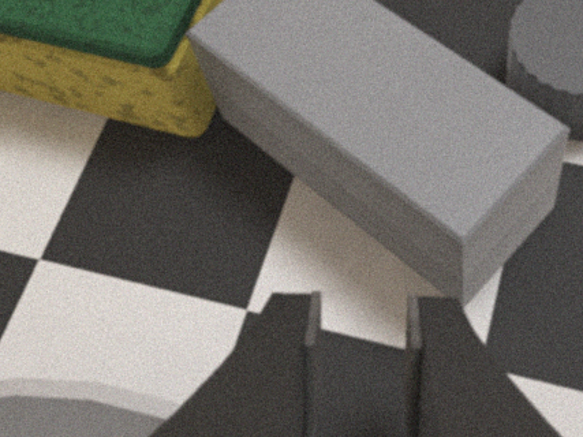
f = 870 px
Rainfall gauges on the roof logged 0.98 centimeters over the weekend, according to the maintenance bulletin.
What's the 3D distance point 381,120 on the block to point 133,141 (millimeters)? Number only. 71
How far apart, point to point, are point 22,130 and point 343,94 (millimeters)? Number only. 89
